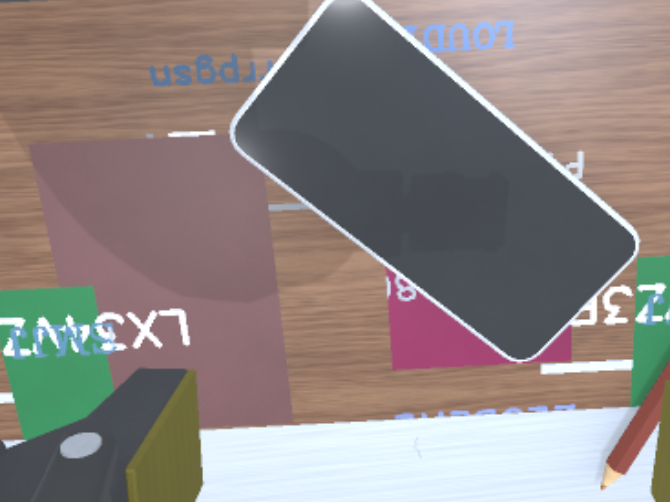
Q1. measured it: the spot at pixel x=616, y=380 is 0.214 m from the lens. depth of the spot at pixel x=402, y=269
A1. 0.2 m

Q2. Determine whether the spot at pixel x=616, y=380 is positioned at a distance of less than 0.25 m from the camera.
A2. Yes

